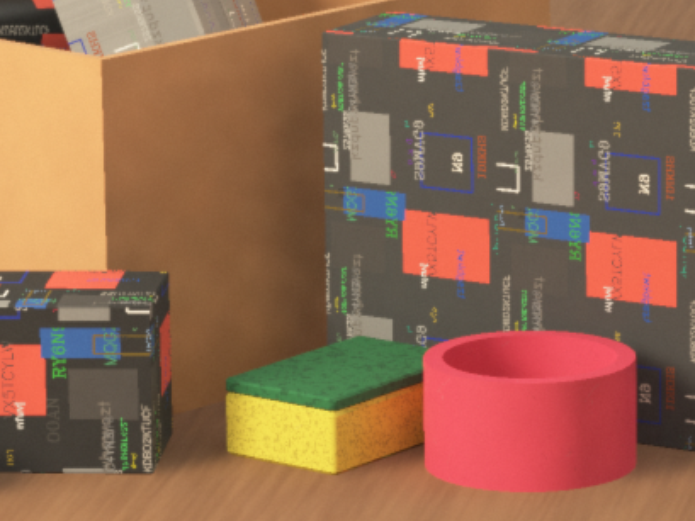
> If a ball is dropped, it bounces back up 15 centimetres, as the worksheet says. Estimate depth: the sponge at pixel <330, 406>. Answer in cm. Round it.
220 centimetres
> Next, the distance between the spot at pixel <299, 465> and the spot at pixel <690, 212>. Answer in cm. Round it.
20 centimetres
